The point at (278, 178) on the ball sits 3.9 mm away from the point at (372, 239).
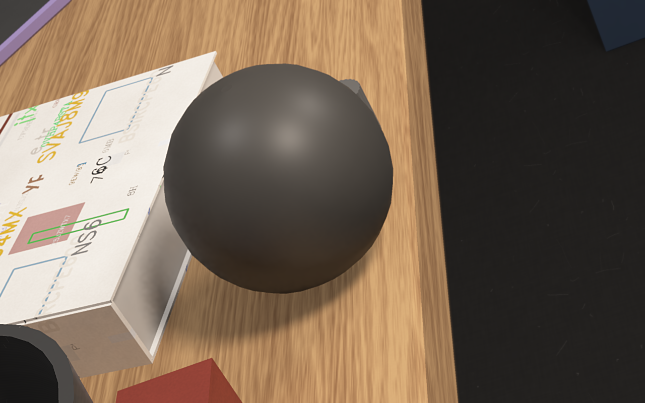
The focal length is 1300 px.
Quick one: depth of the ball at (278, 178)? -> It's about 34.6 cm away.
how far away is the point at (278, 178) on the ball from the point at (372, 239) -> That 3.9 mm doesn't fit this picture. I'd estimate 3.9 cm.
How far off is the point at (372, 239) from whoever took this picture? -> Approximately 37 cm.
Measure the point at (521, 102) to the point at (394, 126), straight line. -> I'd say 166.4 cm.
